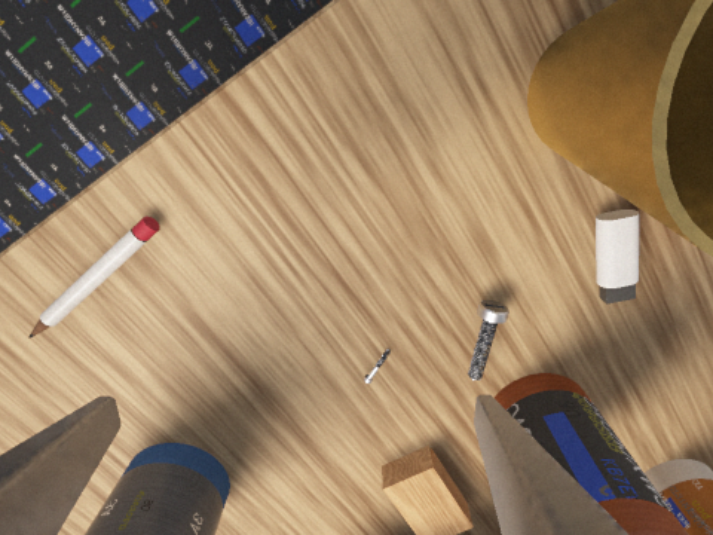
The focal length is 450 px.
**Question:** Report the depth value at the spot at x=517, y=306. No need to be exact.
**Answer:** 9 in.

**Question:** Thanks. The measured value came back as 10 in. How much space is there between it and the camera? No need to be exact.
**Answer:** 10 in.

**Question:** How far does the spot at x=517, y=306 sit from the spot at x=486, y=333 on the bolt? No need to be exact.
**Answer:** 1 in.

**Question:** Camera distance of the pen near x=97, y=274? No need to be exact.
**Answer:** 9 in.

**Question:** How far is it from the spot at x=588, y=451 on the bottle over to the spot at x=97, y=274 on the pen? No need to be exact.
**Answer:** 10 in.

